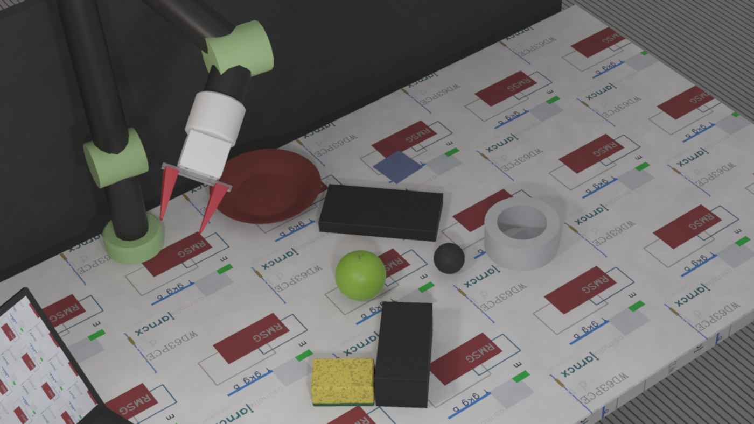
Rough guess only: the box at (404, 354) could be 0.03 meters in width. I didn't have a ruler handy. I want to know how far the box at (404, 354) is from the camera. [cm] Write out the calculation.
True size ~ 7.4 cm
Endpoints: (377, 352), (430, 356)
Size in pixels = sqrt((430 - 377)**2 + (356 - 352)**2) = 53 px
Focal length ~ 1420 px
Distance = focal length * true size / size in pixels = 1420 * 7.4 / 53 = 198.3 cm
